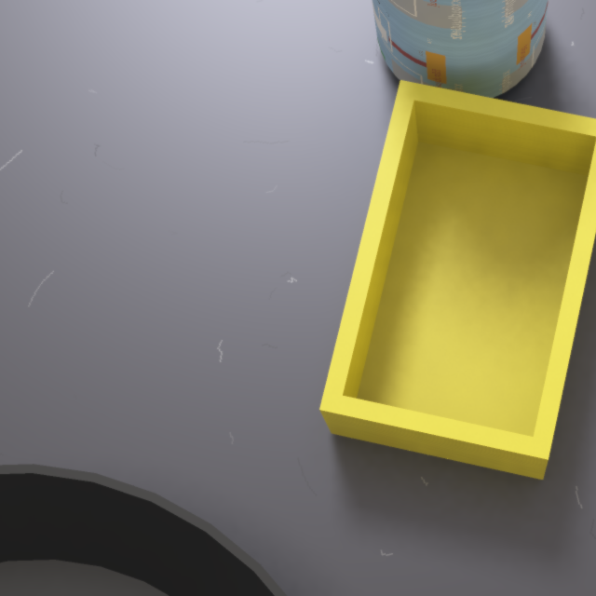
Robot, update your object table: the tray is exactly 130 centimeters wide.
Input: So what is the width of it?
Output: Roughly 7.6 centimeters. The 130 centimeters figure must have the wrong number or unit.
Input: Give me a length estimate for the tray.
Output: 12.4 centimeters.
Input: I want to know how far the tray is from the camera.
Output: 59.3 centimeters.
